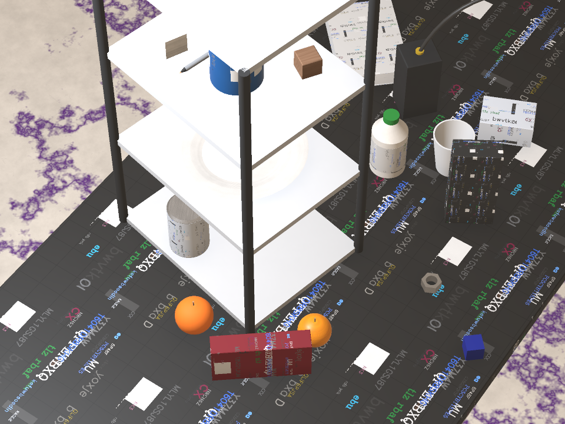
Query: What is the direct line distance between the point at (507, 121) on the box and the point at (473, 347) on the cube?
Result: 0.51 m.
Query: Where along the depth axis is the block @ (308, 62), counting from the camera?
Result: 2.64 m.
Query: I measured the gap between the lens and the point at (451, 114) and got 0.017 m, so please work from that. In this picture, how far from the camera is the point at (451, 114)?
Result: It looks closer to 3.22 m, so I'd double-check that 0.017 m.
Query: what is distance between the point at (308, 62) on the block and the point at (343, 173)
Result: 0.26 m.
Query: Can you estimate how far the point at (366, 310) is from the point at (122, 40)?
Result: 0.66 m.
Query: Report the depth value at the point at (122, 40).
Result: 2.71 m.
